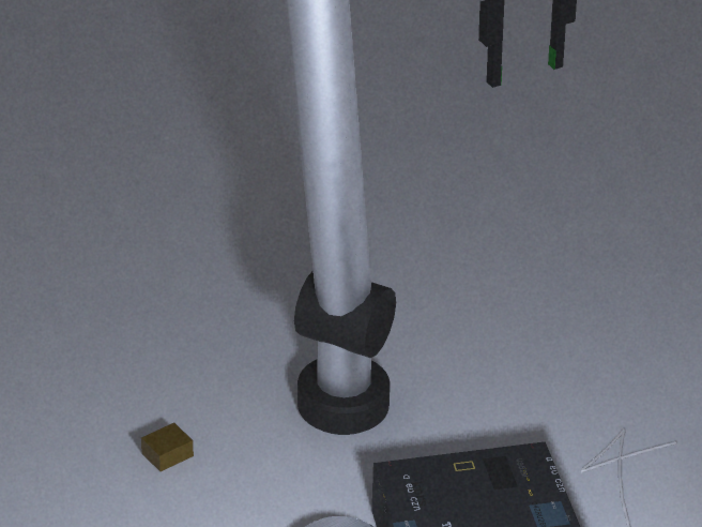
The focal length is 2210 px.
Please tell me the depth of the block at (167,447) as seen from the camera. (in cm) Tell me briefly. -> Approximately 211 centimeters.
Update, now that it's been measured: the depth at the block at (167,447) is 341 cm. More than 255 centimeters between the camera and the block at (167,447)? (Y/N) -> Y.
